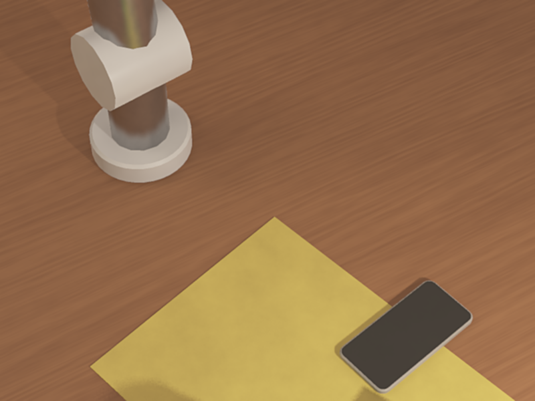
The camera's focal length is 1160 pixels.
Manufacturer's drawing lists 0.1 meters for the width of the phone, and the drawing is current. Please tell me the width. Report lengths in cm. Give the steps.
Actual size = 10.0 cm (your figure)
There's nothing to calculate: the width is 10.0 cm.
